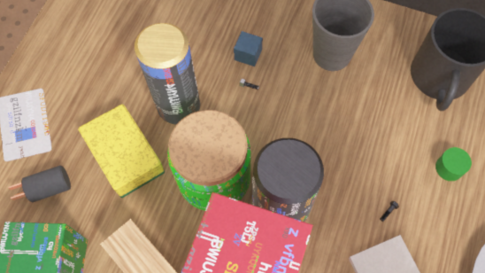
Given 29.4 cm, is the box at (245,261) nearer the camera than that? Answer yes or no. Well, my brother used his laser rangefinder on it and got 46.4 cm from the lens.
no

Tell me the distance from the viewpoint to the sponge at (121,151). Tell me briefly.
That's 76.2 cm.

